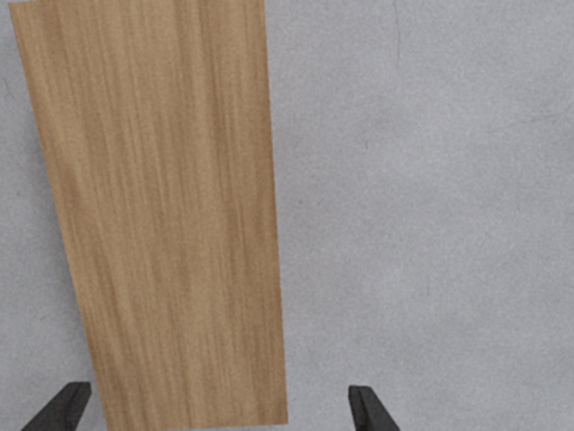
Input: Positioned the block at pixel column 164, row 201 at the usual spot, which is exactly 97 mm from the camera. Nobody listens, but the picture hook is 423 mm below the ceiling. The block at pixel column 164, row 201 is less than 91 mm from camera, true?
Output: no
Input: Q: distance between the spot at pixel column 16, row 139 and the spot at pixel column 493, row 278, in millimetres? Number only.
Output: 128
